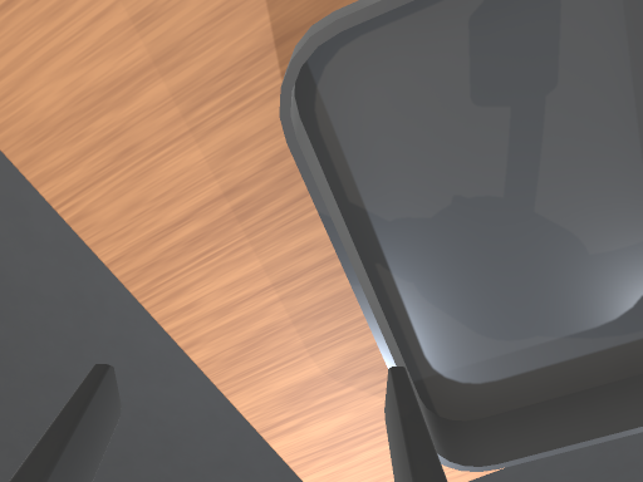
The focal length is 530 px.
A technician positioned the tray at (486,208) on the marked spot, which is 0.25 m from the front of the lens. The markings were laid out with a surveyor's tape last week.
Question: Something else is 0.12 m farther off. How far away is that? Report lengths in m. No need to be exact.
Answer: 0.37 m

